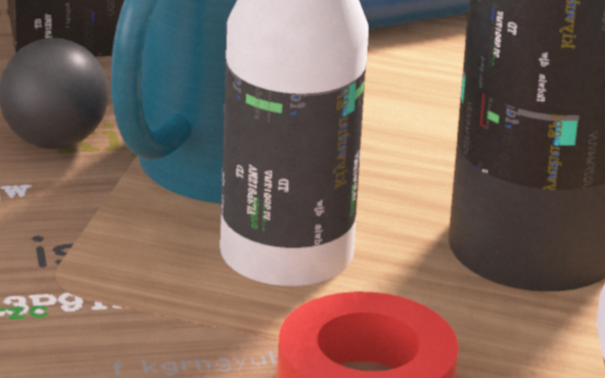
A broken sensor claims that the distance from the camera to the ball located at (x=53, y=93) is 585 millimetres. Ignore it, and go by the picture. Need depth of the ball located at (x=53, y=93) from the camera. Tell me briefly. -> Around 890 millimetres.
